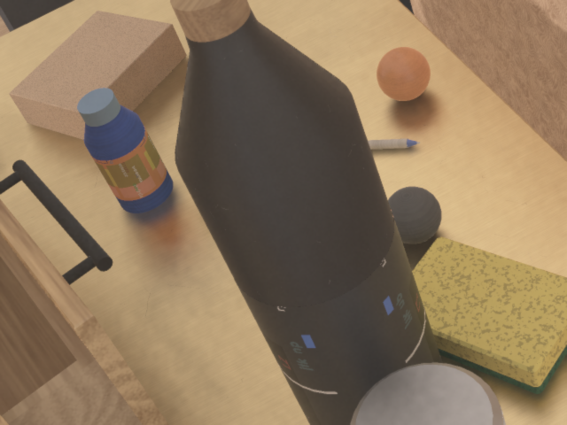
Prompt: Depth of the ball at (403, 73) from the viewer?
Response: 80cm.

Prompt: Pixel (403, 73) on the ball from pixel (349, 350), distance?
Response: 33.4cm.

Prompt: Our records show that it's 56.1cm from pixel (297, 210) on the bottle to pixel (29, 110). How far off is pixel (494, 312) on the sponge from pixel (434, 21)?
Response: 68.6cm.

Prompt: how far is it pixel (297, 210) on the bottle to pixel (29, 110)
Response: 56.1cm.

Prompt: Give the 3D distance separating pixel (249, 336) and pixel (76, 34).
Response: 42cm.

